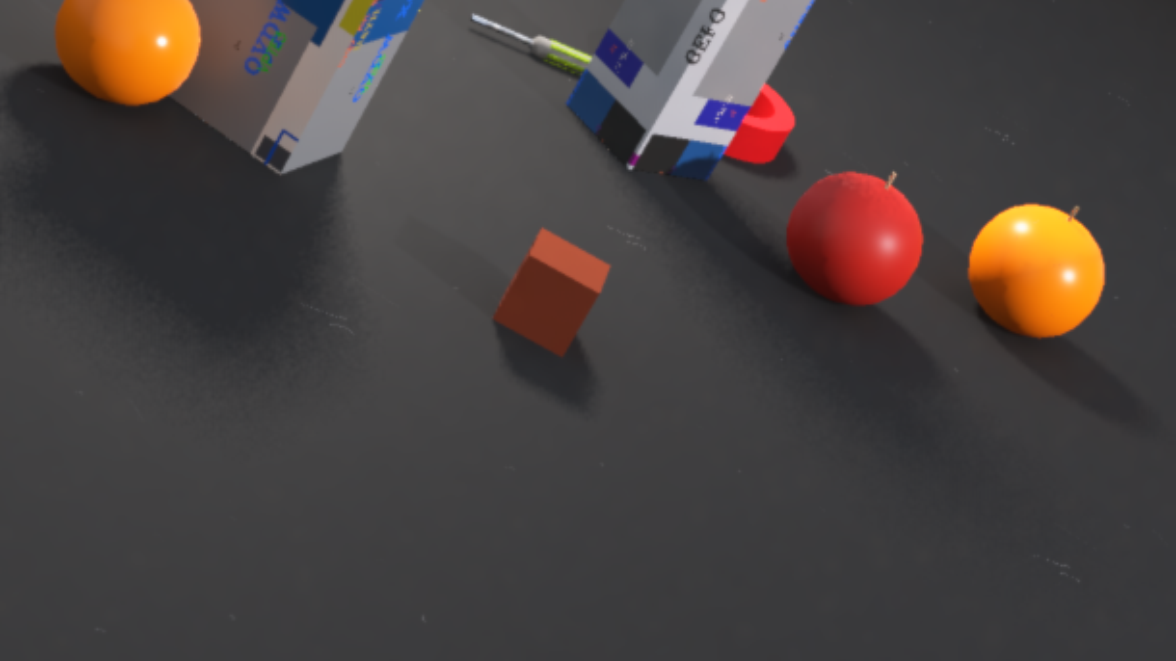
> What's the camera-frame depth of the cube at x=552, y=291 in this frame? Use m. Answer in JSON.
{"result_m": 1.47}
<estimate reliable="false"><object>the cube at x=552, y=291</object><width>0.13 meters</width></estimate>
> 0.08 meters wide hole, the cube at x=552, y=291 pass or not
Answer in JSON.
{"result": true}
